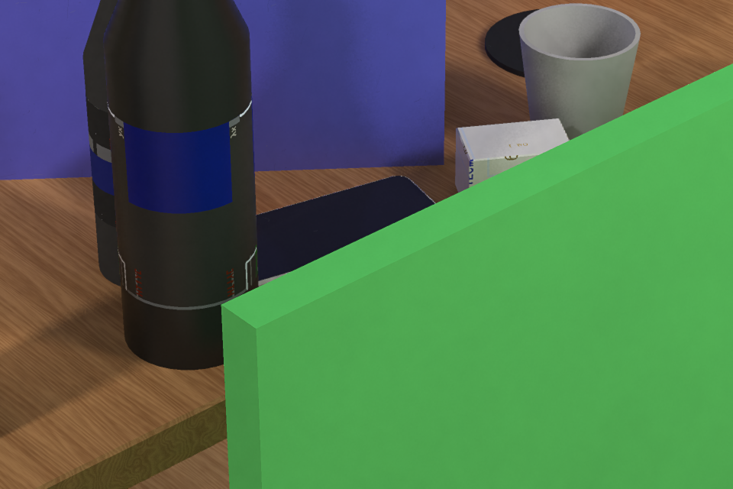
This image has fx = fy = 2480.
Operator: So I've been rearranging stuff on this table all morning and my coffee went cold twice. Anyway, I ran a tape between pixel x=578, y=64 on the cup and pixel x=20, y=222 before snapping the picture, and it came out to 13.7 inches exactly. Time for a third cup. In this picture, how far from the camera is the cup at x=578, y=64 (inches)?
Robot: The cup at x=578, y=64 is at a depth of 58.8 inches.
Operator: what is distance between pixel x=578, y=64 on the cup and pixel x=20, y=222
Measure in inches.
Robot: The 3D distance between pixel x=578, y=64 on the cup and pixel x=20, y=222 comes to 13.7 inches.
